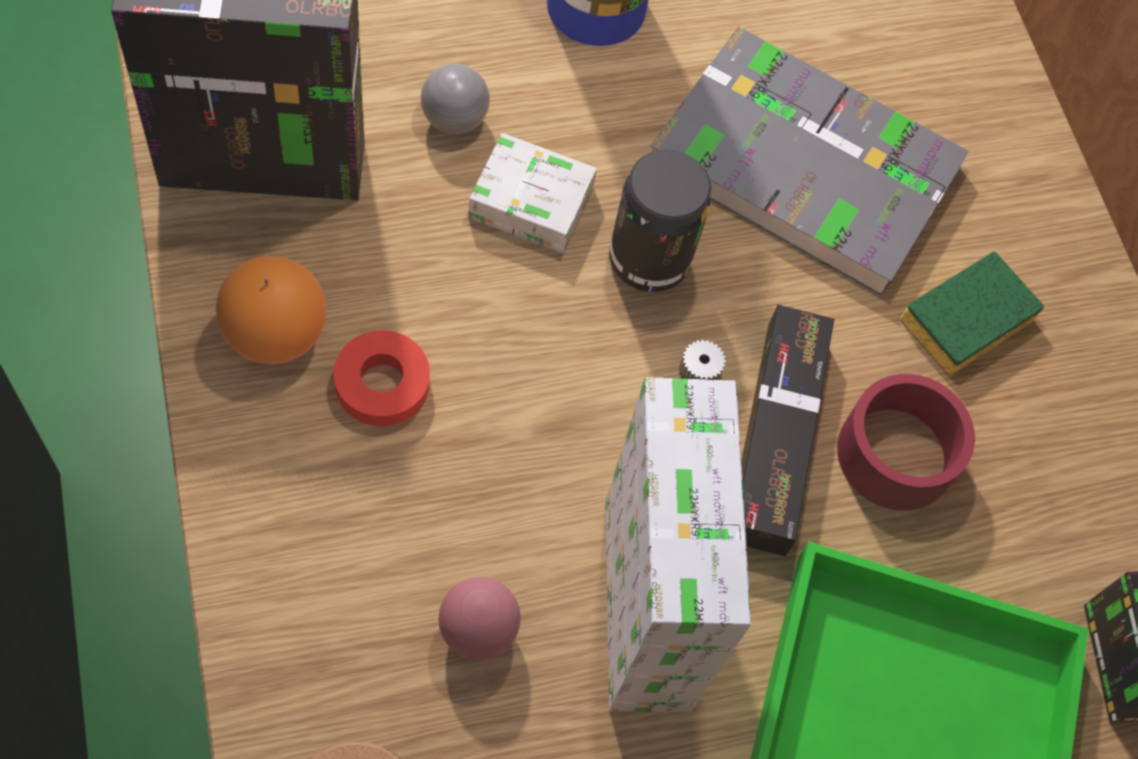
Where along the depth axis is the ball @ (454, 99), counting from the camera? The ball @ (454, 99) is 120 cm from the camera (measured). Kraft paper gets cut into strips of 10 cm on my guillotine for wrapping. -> 120 cm
